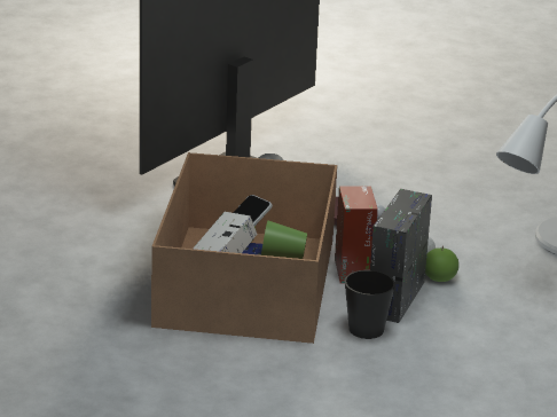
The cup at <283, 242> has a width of 0.08m.
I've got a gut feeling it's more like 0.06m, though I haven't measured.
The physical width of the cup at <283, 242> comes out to 0.08m.
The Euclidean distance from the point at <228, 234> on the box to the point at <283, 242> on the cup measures 0.11m.
